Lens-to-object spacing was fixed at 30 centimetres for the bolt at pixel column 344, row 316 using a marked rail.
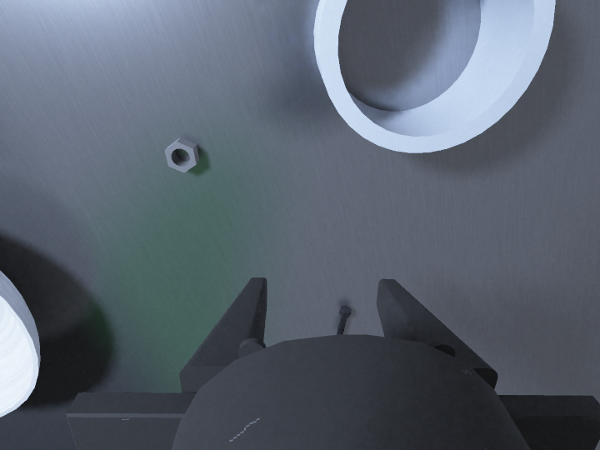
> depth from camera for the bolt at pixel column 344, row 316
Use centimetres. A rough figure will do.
30 centimetres.
